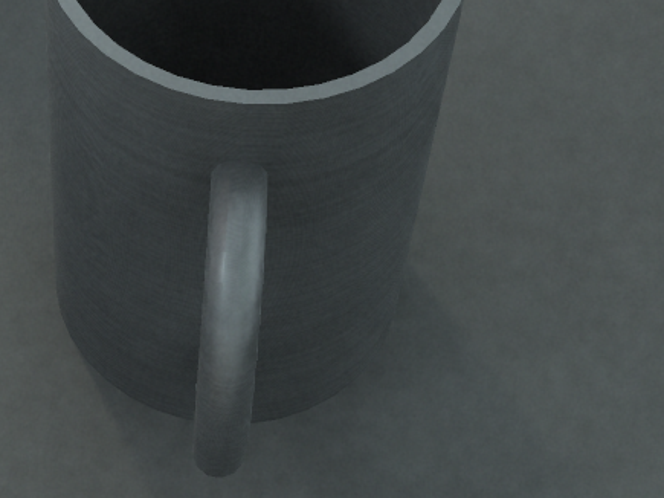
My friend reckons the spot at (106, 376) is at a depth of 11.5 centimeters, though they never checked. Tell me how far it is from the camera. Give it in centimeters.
41.7
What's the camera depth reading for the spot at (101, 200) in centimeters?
36.7
